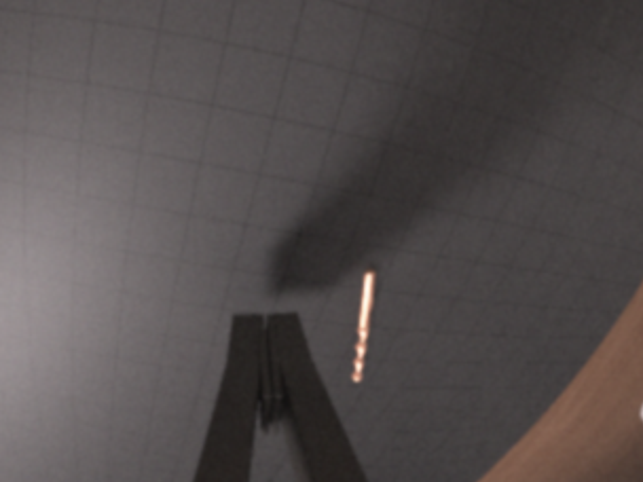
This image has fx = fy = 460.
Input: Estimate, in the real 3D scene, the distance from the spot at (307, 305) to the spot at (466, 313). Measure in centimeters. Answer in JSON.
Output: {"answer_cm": 7}
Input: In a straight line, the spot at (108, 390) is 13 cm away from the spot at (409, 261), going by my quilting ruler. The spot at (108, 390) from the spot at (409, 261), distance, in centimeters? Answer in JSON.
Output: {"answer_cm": 13}
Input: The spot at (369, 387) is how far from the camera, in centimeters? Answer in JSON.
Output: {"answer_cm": 19.8}
